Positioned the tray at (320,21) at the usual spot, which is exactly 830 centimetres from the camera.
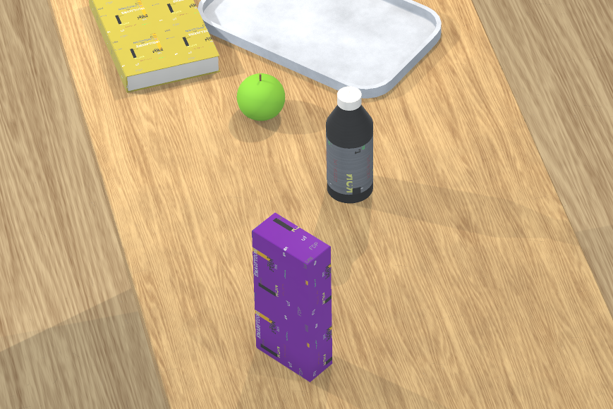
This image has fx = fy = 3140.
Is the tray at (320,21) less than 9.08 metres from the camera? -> yes
